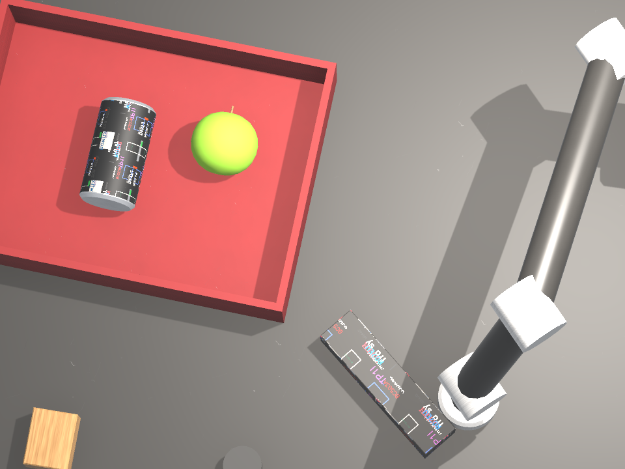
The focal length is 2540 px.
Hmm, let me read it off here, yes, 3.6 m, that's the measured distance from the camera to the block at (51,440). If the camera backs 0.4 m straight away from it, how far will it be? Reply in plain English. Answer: That would be 4 m.
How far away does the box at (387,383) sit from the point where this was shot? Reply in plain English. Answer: Depth: 3.6 m.
